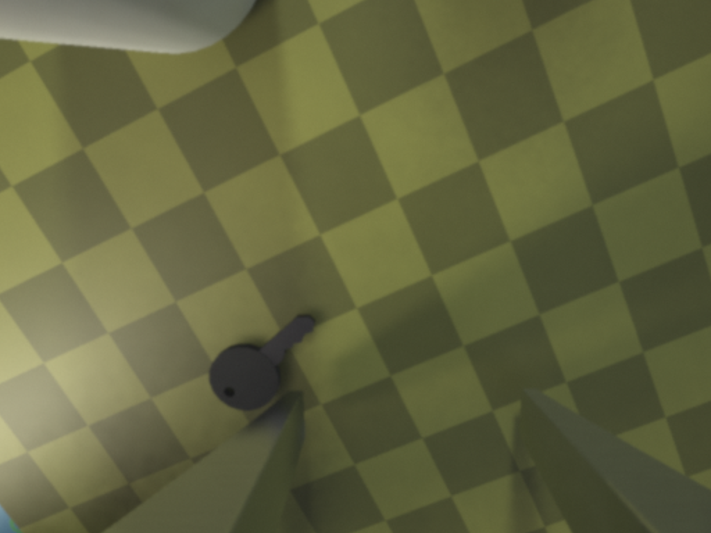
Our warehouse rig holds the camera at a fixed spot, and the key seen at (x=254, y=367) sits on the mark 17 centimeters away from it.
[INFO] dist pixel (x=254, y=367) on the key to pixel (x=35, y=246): 8 centimeters
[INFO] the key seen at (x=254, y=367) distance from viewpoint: 17 centimeters
